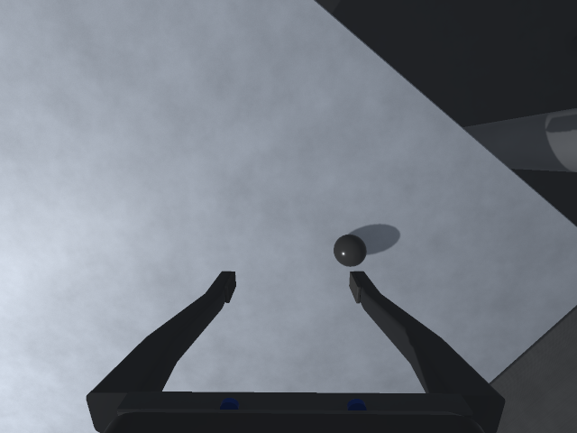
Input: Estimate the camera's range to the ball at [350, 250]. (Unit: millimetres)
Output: 283mm.
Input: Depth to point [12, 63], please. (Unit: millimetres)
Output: 270mm.
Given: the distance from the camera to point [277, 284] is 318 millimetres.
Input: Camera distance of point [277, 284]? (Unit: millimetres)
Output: 318mm.
